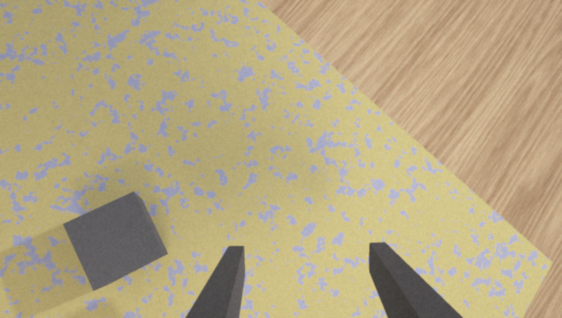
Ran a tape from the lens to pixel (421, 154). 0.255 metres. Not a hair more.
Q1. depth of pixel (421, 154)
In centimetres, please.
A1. 25.5

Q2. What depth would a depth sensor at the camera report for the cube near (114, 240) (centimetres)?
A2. 17.9

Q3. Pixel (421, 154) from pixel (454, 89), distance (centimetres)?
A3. 84.4

